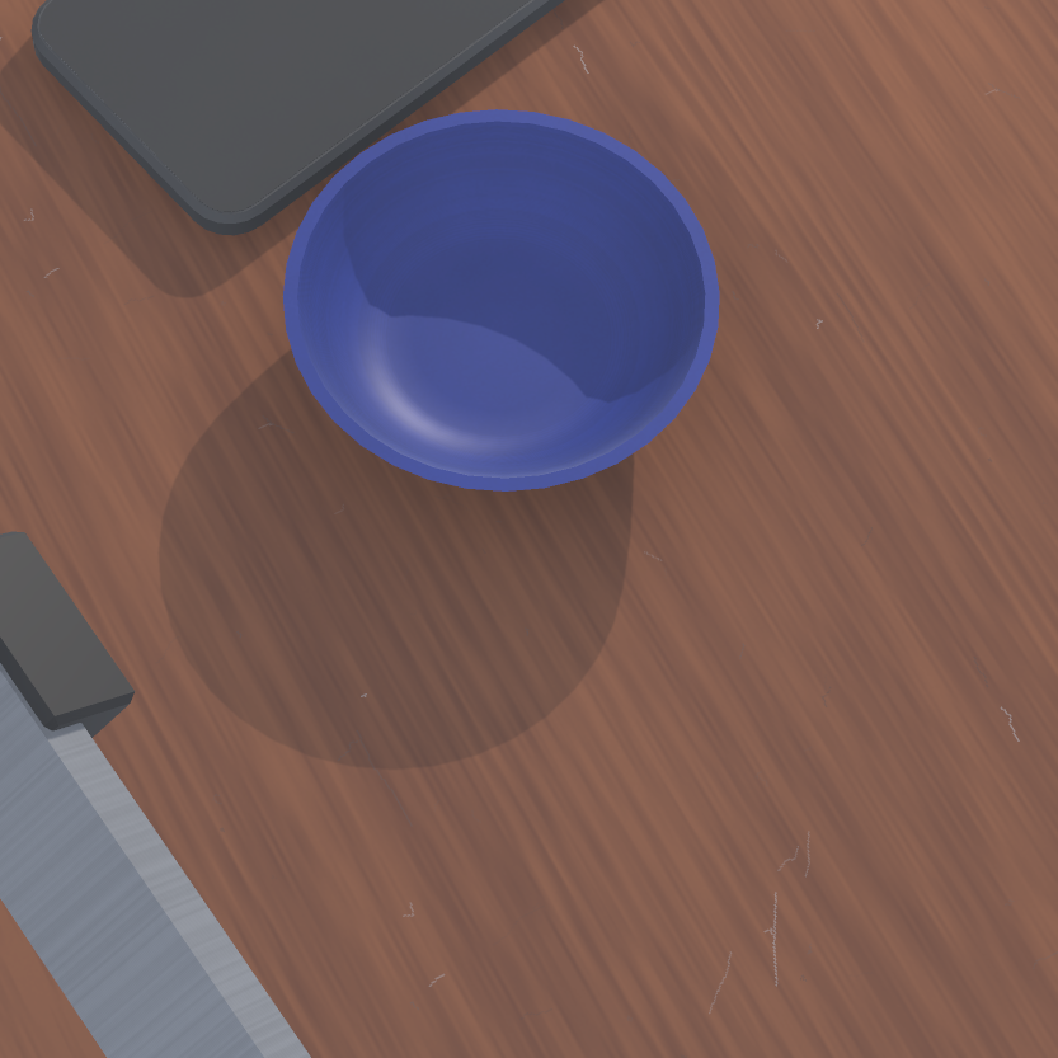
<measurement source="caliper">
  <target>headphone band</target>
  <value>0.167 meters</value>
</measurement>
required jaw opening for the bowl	0.091 meters
